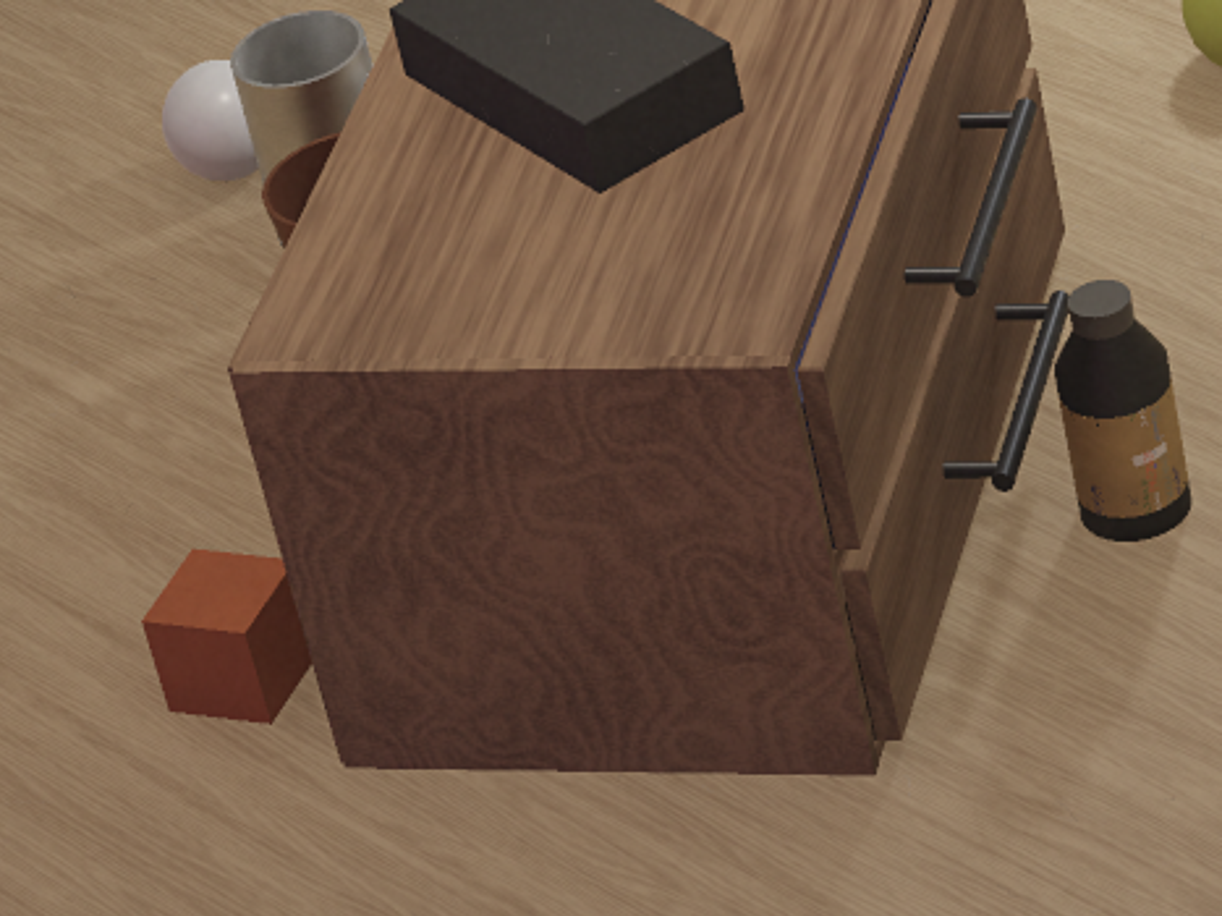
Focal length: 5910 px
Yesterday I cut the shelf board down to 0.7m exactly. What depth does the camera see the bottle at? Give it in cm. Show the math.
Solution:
Physical size: about 13.3 cm
Edge pixels: (1097, 280), (1140, 541)
Size in pixels = sqrt((1140 - 1097)^2 + (541 - 280)^2) = 265 px
Depth = focal length * physical size / size in pixels = 5910 * 13.3 / 265 = 296.6 cm
